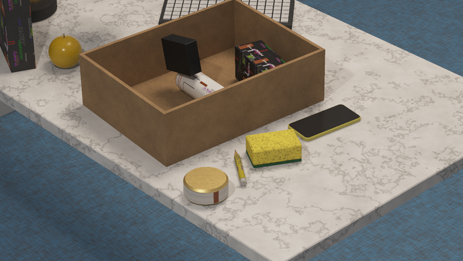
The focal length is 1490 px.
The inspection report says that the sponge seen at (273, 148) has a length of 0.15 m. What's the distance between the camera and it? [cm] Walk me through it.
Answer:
True span ≈ 15.0 cm (from the question)
Opposite edges: (246, 152), (301, 144)
Span in the image = √((301 - 246)² + (152 - 144)²) = 56 px
Depth = focal length · true span / span in the image = 1490 · 15.0 / 56 = 399.1 cm
